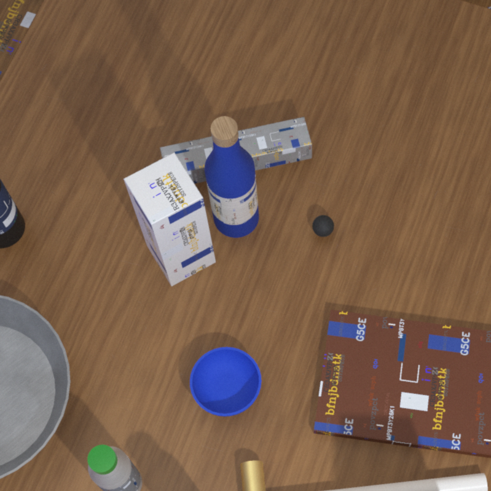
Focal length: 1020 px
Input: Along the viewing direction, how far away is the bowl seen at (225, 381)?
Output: About 1268 mm from the camera.
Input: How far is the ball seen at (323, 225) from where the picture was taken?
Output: The ball seen at (323, 225) sits about 1316 mm away.
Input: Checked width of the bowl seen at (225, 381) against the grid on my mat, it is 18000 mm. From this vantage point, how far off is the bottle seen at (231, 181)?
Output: It's about 1199 mm away.
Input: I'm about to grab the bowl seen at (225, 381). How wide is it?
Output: That 18000 mm doesn't fit this picture. I'd estimate 86 mm.
